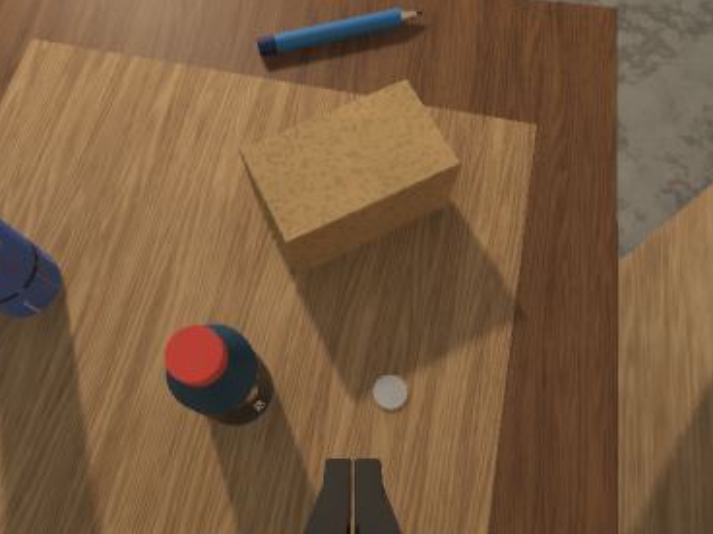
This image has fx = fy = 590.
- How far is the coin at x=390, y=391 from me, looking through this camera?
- 41.1 centimetres, roughly.
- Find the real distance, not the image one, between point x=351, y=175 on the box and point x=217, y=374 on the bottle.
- Roughly 16.7 centimetres.
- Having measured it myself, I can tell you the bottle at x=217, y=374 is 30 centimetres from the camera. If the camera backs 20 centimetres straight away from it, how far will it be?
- That would be 50 centimetres.
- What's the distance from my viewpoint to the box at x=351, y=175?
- Depth: 39.4 centimetres.
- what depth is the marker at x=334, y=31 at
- The depth is 50.1 centimetres.
